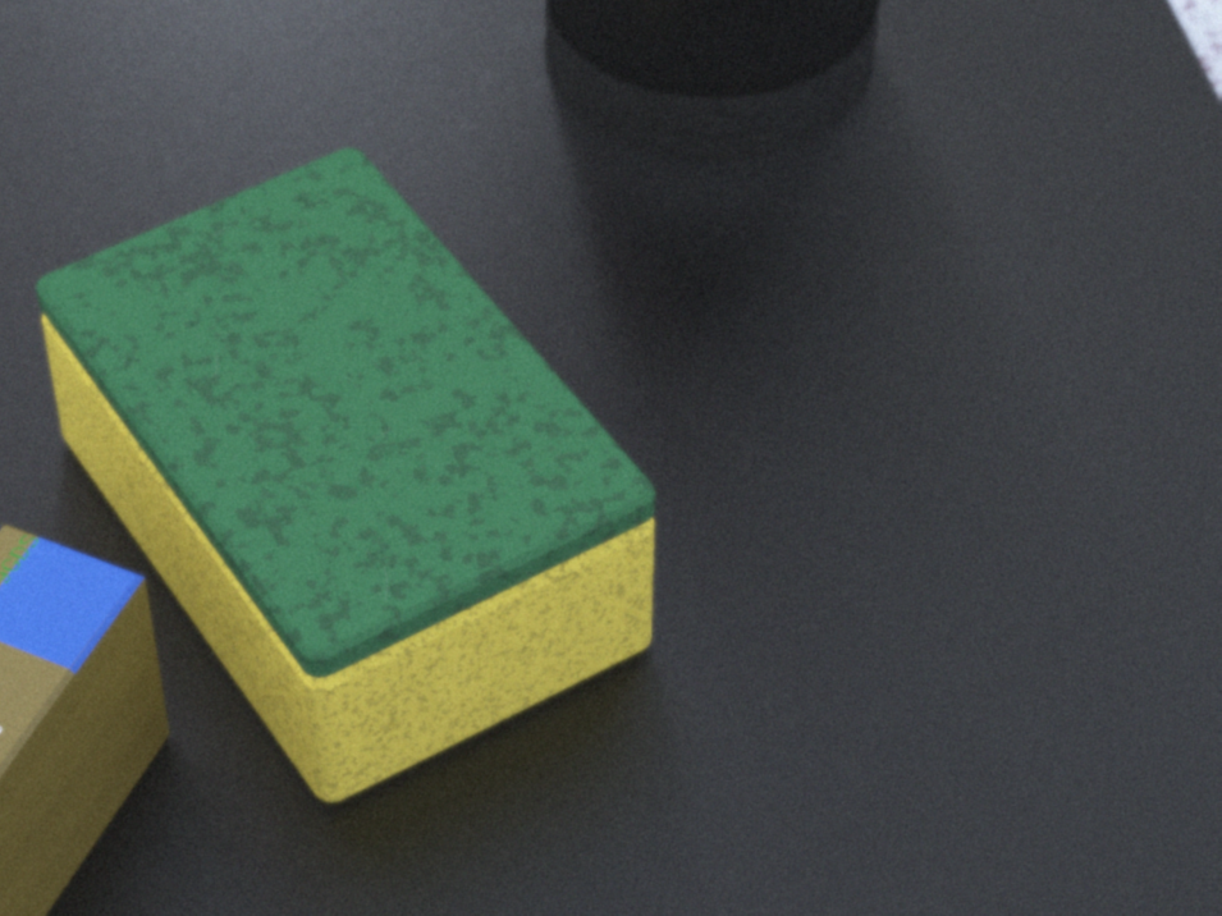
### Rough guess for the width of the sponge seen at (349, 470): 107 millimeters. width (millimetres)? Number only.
67

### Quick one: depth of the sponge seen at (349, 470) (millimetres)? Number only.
456

